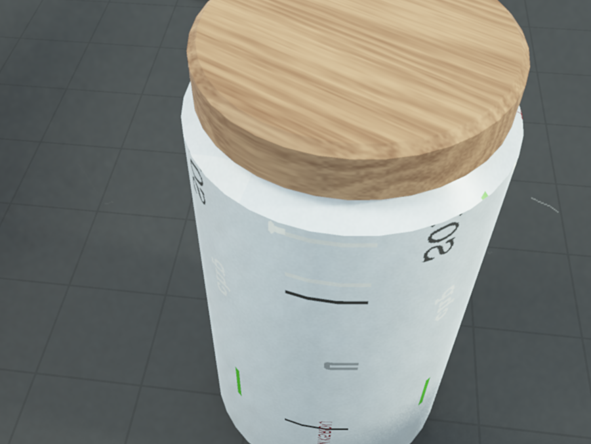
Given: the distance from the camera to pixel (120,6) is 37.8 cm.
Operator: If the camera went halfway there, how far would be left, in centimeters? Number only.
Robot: 18.9
